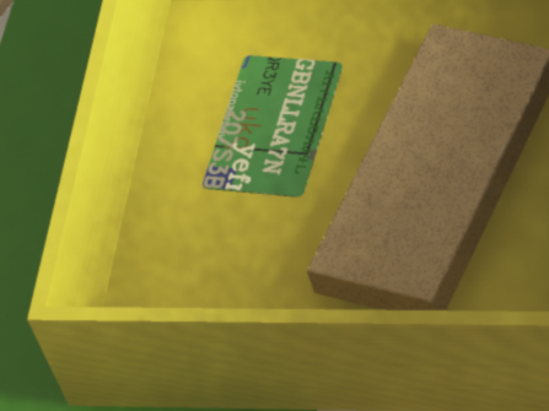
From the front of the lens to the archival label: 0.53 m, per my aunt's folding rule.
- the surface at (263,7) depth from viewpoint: 1.68 m.
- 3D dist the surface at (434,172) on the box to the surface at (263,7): 0.17 m.
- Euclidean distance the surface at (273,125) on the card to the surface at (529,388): 0.23 m.
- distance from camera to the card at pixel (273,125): 1.63 m.
